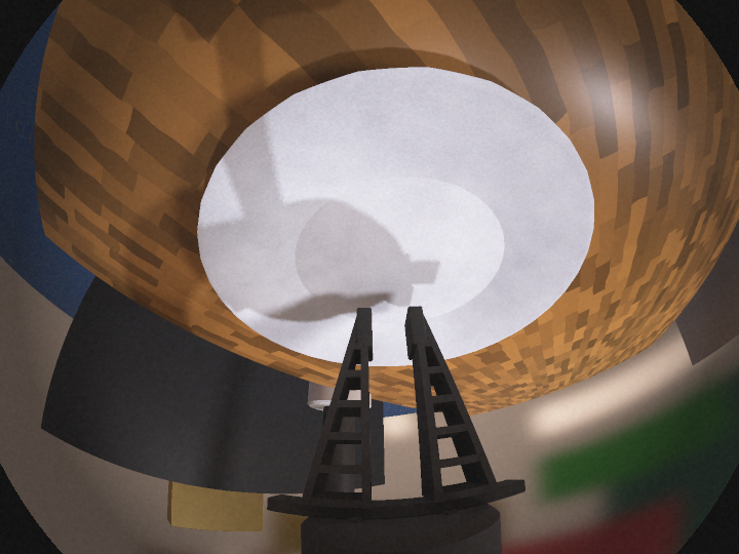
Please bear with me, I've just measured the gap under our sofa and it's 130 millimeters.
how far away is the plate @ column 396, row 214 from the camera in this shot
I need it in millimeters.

96 millimeters

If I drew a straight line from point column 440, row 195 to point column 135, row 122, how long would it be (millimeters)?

124 millimeters

